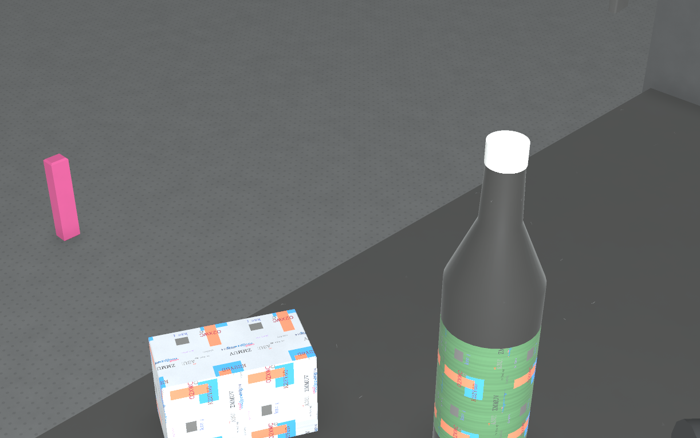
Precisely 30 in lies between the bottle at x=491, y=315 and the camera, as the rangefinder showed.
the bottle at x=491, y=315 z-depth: 30 in
